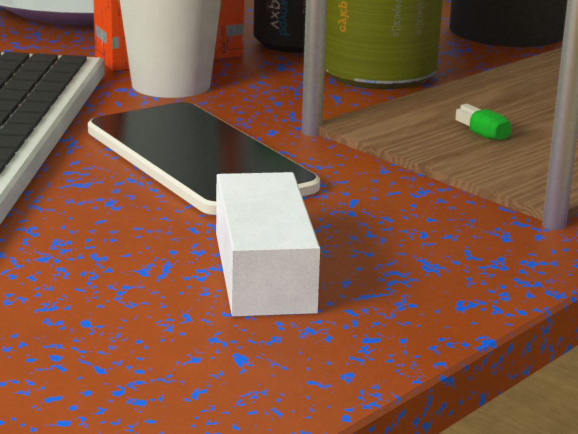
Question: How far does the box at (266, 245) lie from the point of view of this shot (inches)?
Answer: 22.6

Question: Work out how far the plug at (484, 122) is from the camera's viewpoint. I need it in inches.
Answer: 30.6

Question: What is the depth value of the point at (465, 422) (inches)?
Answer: 76.6

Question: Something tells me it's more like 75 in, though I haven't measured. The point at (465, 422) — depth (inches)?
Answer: 76.6

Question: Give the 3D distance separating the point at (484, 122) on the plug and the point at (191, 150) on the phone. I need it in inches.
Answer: 6.8

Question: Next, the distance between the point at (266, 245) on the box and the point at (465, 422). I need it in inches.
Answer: 56.1

